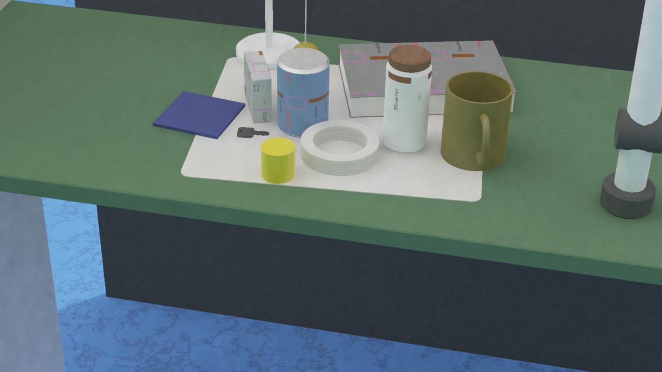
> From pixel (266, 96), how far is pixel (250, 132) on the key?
0.06 meters
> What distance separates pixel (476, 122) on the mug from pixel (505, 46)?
0.69 meters
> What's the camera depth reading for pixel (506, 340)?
2.64 meters
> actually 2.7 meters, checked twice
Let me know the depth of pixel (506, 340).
2.7 meters
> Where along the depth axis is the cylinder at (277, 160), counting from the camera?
1.62 meters
